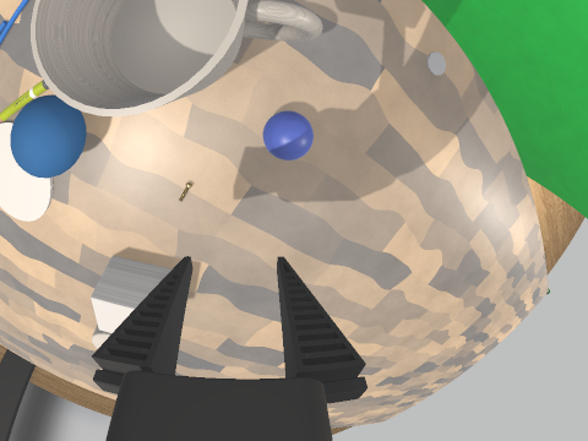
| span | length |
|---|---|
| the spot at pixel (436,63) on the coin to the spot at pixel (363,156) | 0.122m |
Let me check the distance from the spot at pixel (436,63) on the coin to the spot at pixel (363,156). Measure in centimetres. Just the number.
12.2

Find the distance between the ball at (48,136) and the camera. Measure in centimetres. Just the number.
10.9

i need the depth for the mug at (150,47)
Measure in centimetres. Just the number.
14.2

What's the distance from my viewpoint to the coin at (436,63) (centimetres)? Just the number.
19.1

